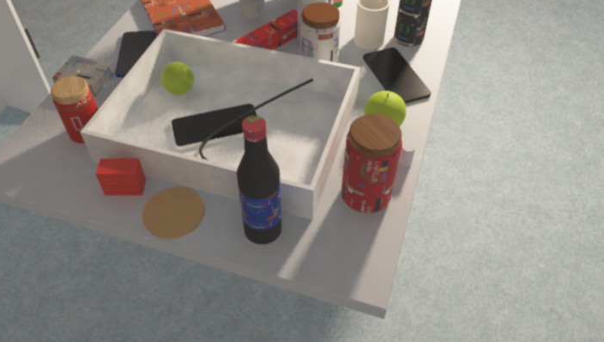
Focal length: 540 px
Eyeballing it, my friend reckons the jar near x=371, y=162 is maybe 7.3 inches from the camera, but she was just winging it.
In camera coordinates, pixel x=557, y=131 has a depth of 86.3 inches.
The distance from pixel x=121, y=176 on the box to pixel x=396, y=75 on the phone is 22.2 inches.
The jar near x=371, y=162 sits 30.3 inches from the camera.
